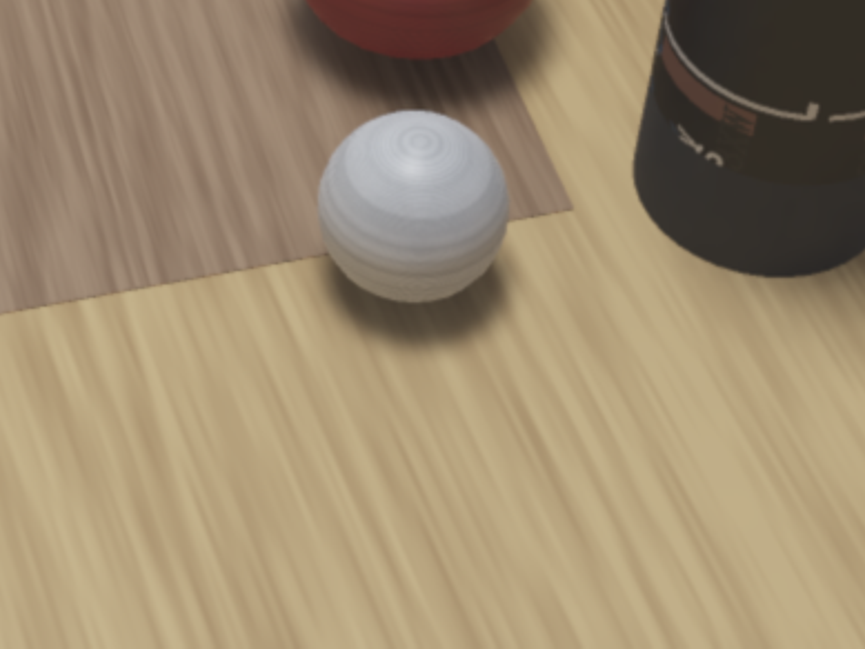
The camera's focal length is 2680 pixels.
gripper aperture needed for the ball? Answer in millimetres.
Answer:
About 52 millimetres across.
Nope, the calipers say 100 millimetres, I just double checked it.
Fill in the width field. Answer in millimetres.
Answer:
From what you told me, 100 millimetres.
